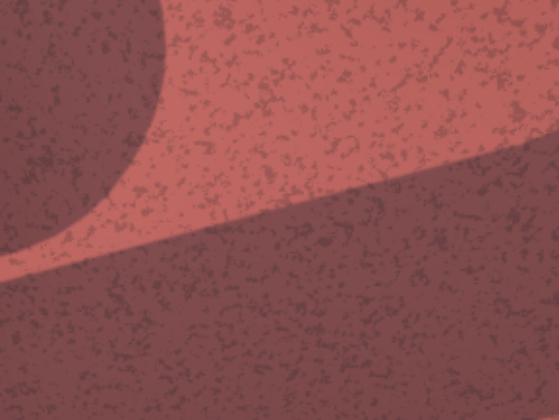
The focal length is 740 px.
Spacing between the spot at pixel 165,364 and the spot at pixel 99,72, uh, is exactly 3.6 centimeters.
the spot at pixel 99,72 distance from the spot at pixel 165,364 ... 3.6 centimeters
